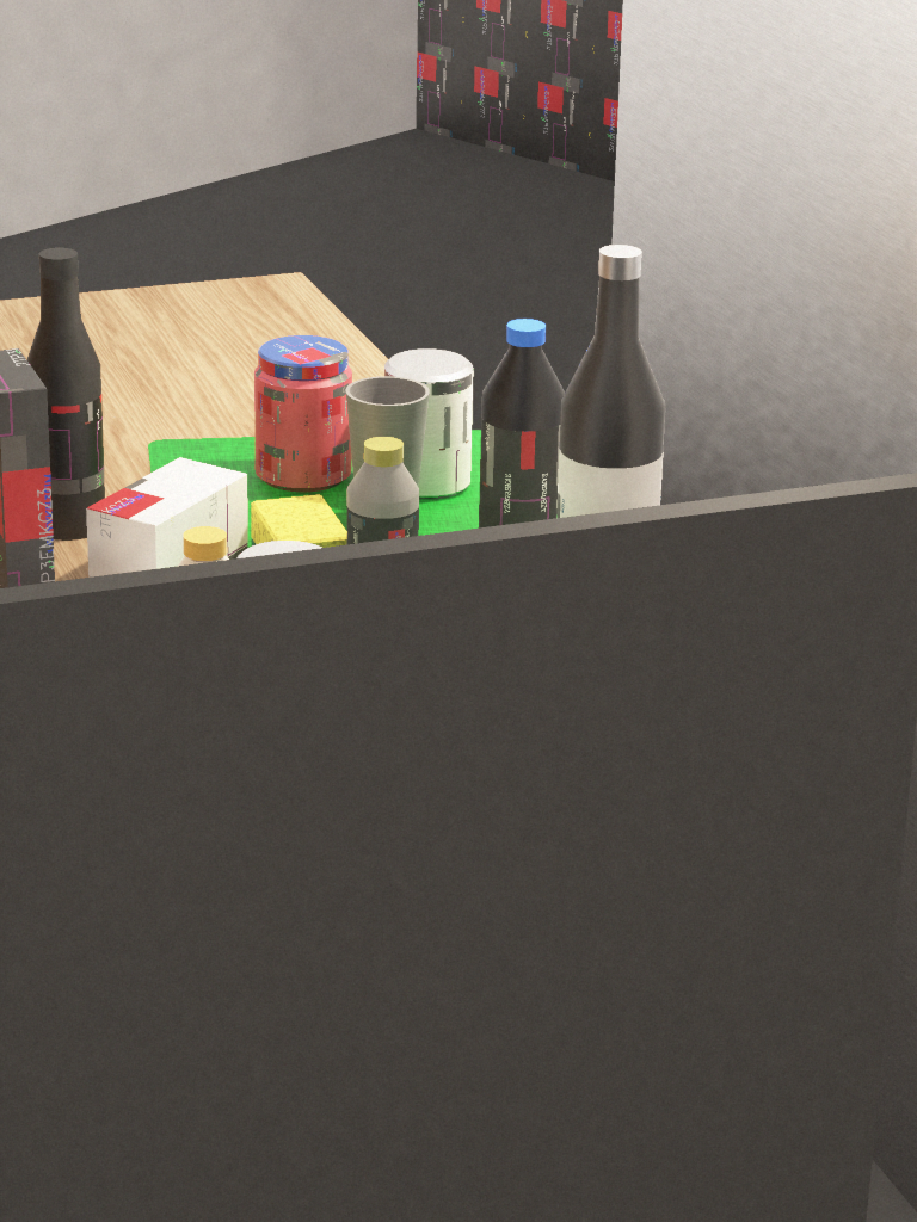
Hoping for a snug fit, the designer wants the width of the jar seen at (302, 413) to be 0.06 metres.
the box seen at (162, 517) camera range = 2.14 metres.
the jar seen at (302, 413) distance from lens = 2.34 metres.
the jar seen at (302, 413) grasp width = 0.08 metres.
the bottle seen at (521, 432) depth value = 2.21 metres.
